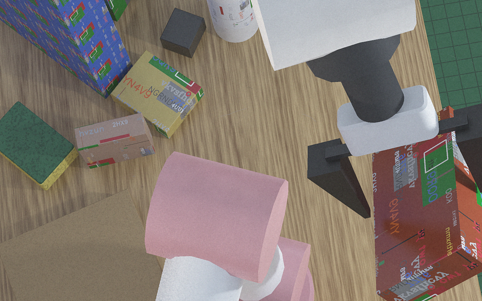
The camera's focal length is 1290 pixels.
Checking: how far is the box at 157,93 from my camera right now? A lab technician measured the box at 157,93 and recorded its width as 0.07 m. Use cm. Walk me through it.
Real size = 7.0 cm (as stated)
Opposite edges: (127, 73), (187, 115)
Size in the image = √((187 − 127)² + (115 − 73)²) = 73 px
Distance from the camera = focal length × real size ÷ size in the image = 1290 × 7.0 ÷ 73 = 123.7 cm
